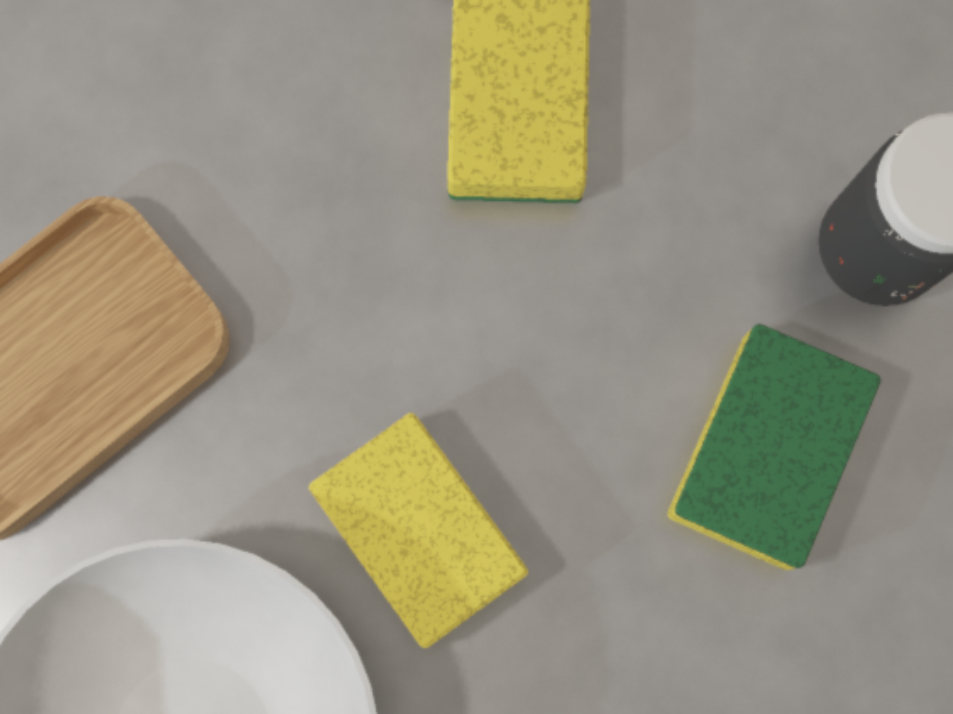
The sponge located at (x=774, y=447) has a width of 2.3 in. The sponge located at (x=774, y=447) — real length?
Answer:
3.5 in.
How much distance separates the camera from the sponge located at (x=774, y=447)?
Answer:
22.1 in.
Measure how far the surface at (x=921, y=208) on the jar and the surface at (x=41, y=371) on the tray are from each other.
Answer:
14.3 in.
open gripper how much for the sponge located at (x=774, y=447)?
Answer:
2.3 in.
